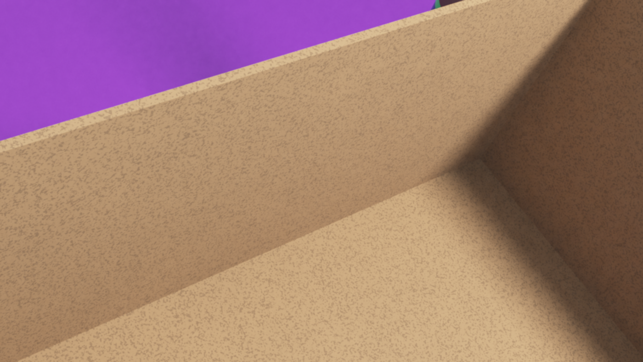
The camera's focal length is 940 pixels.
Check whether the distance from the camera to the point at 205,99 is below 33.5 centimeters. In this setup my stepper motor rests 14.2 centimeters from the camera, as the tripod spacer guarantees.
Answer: No
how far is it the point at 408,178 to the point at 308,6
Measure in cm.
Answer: Roughly 136 centimeters
